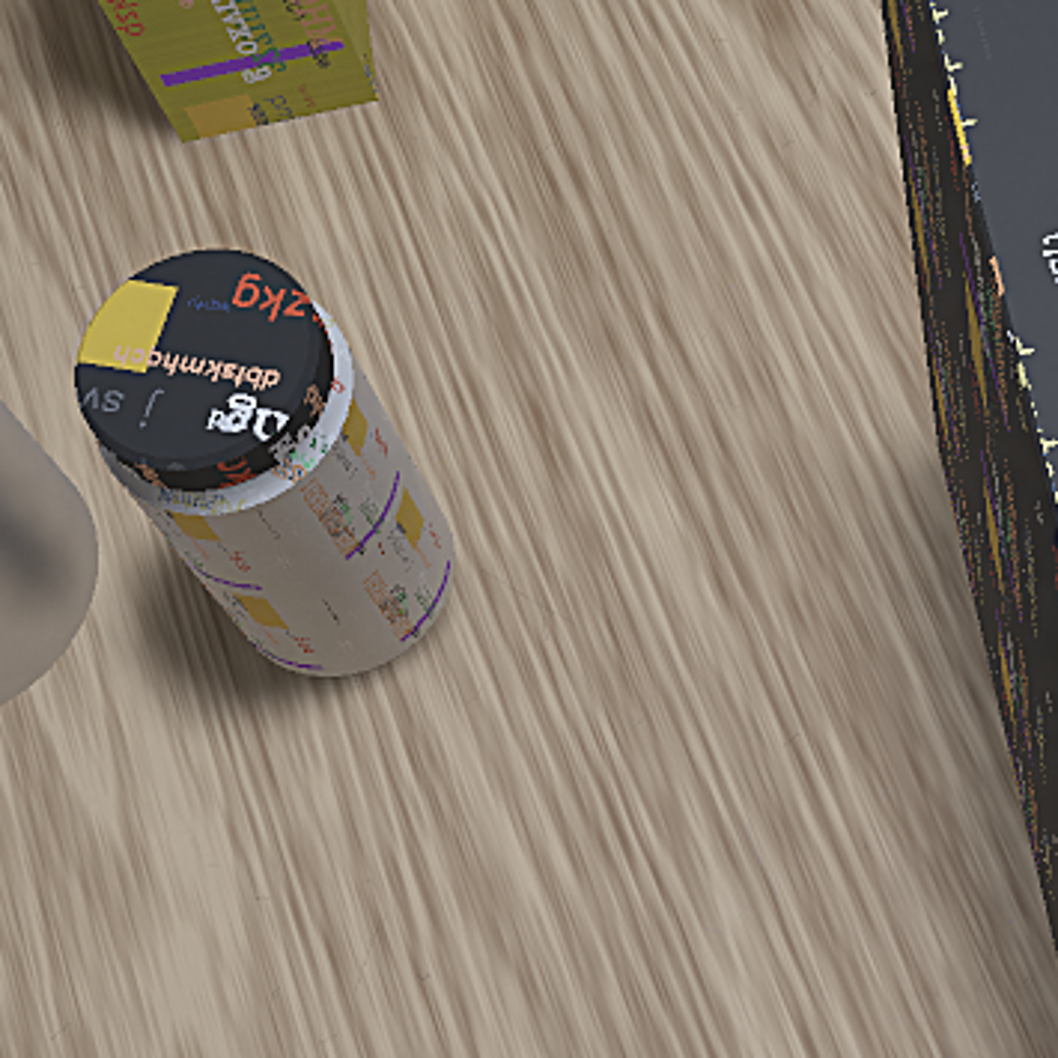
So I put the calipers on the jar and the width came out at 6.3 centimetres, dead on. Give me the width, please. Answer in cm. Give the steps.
Actual size ~ 6.3 cm (as stated)
Answer: 6.3 cm
